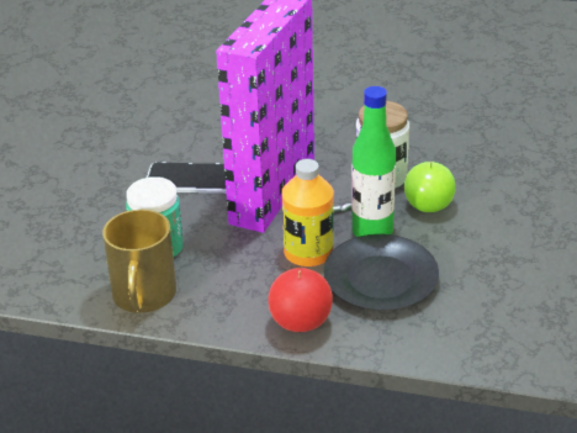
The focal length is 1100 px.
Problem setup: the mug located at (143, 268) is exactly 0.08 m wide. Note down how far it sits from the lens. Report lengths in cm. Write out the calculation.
Actual span = 8.0 cm (your figure)
Edges: (107, 265), (173, 256)
Apparent span = √((173 - 107)² + (265 - 256)²) = 67 px
Depth = focal length · actual span / apparent span = 1100 · 8.0 / 67 = 131.3 cm
